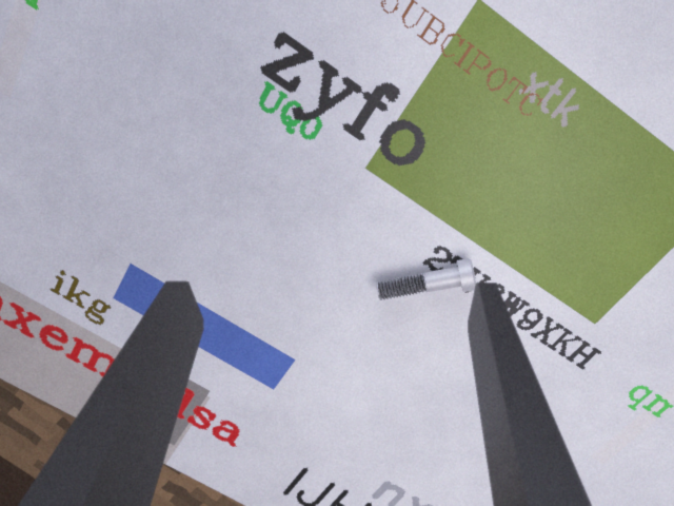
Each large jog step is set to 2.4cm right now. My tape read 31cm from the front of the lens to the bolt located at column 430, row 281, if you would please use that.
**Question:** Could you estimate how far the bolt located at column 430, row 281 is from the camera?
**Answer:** The depth is 31cm.

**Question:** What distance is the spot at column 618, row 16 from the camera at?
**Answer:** The camera is 25.1cm from the spot at column 618, row 16.

